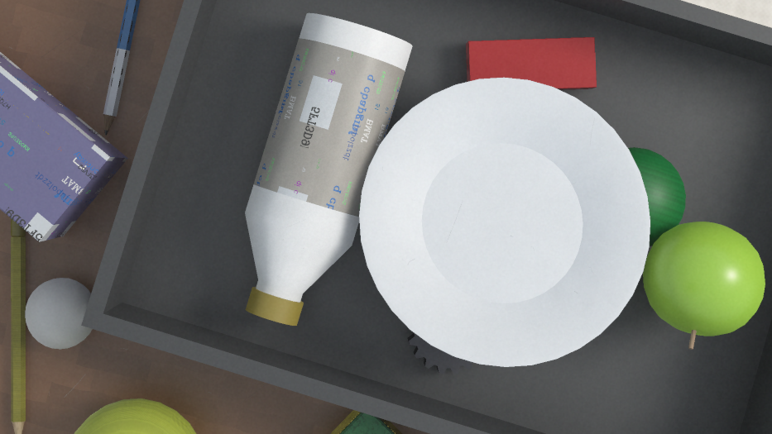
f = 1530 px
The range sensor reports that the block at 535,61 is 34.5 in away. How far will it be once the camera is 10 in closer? 24.5 in
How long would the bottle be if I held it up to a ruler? around 6.6 in
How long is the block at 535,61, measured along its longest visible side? around 2.9 in
